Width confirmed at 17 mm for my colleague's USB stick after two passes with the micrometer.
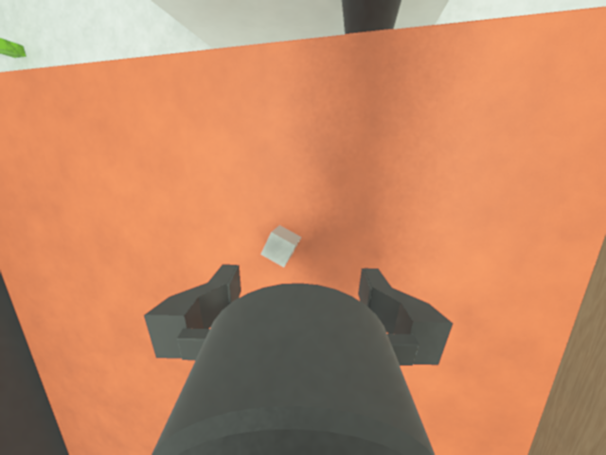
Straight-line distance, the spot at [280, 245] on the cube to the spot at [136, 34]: 1399 mm.
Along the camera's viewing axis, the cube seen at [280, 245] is 242 mm out.
